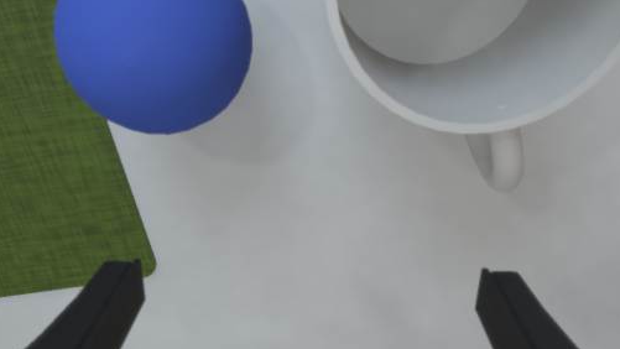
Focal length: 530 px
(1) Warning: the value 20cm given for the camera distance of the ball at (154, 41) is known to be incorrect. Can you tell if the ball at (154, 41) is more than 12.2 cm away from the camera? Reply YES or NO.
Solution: YES.
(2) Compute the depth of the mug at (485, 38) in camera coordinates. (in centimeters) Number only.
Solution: 21.8
